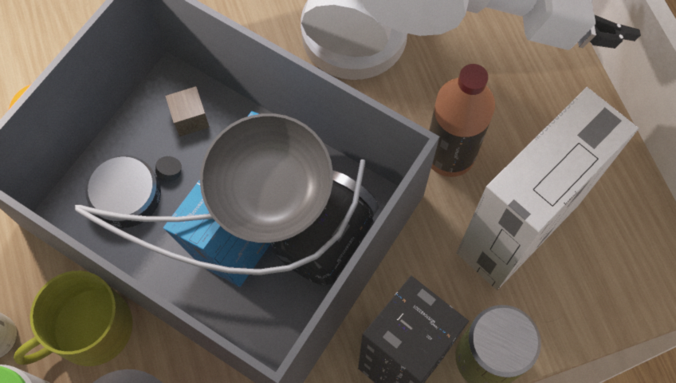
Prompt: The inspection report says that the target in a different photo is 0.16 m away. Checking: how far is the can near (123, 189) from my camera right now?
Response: 0.957 m

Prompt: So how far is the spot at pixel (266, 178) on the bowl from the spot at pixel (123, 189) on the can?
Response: 0.197 m

